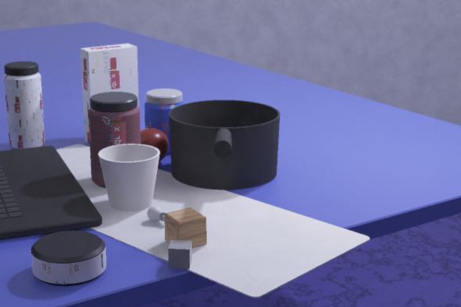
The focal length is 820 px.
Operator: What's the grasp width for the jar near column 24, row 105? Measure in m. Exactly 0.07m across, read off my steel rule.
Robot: 0.07
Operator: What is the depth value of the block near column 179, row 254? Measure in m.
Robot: 1.124
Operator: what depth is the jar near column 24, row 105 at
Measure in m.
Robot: 1.622
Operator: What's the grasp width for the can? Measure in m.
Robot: 0.098
